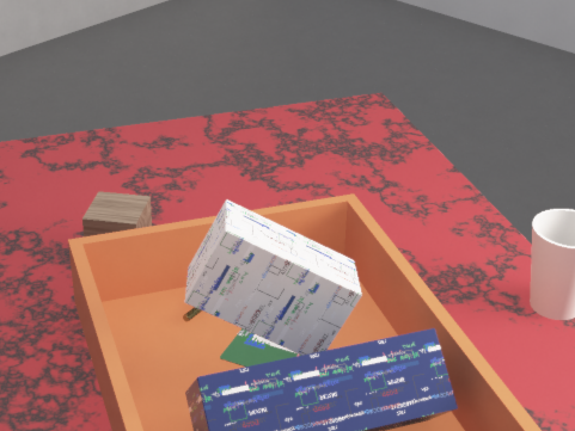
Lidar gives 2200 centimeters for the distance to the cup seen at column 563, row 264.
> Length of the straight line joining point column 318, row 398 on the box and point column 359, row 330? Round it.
About 20 centimeters, straight-line.
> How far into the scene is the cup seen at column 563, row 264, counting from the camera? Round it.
Roughly 98 centimeters. The 2200 centimeters figure must have the wrong number or unit.
